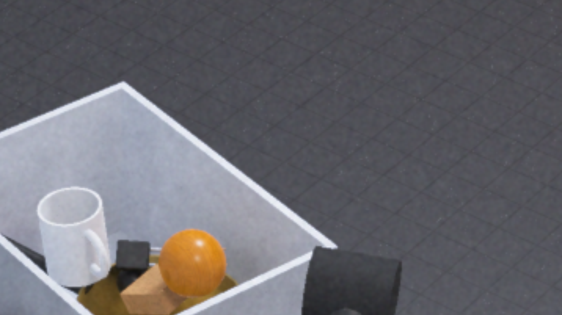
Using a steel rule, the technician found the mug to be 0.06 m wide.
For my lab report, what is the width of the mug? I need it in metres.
0.06 m
